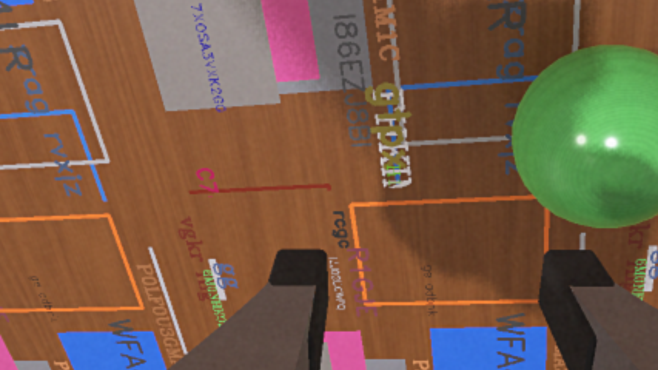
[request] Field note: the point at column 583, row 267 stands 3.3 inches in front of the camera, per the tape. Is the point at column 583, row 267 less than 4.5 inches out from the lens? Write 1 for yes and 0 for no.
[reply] 1
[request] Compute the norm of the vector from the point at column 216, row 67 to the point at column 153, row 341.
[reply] 5.2 inches
